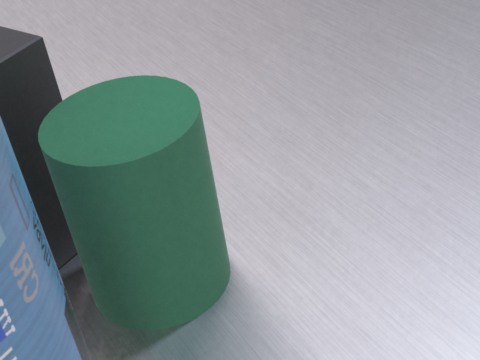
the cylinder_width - 0.053 m
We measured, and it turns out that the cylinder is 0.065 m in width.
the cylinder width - 0.065 m
